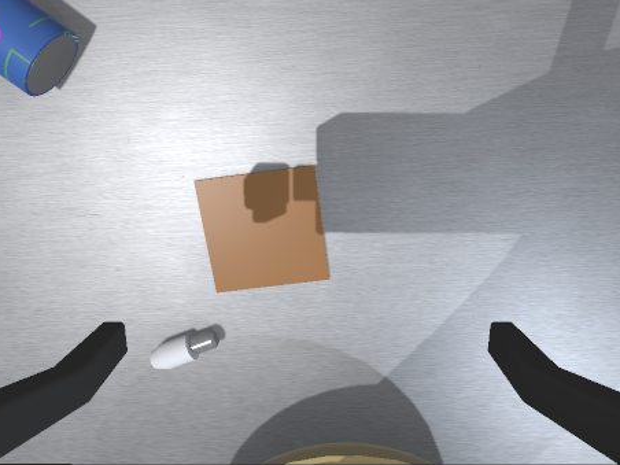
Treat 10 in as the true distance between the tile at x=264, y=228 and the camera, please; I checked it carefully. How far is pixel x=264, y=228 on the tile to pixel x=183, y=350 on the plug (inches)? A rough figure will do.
3
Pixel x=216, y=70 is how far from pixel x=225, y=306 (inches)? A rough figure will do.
5
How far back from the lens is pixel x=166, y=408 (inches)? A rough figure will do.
11
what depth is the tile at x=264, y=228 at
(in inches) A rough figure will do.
10
